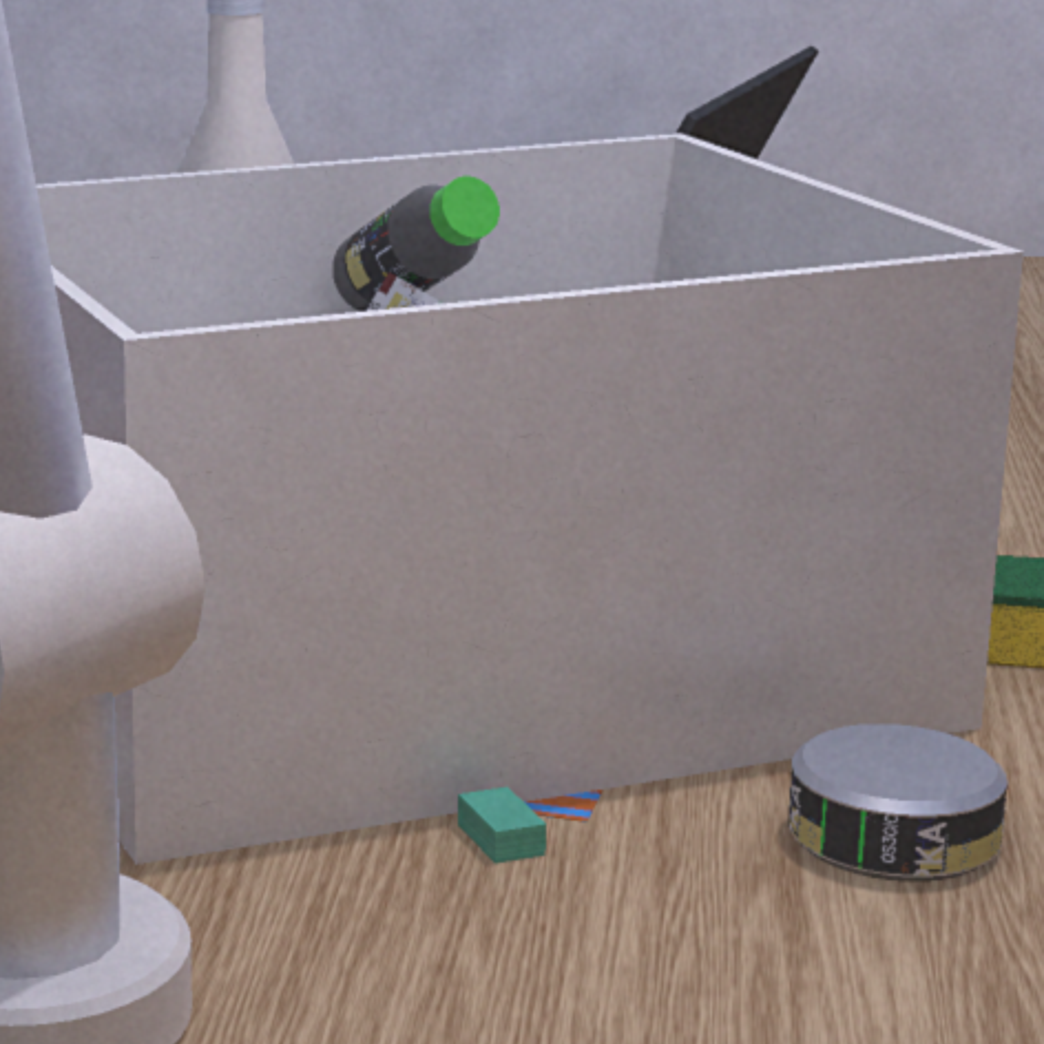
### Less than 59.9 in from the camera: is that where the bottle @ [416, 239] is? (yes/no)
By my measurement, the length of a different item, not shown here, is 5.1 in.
Yes.

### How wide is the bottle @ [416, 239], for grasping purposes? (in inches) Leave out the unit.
1.7

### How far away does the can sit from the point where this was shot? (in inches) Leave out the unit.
40.4

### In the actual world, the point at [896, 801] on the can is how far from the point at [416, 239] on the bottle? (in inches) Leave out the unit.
14.1

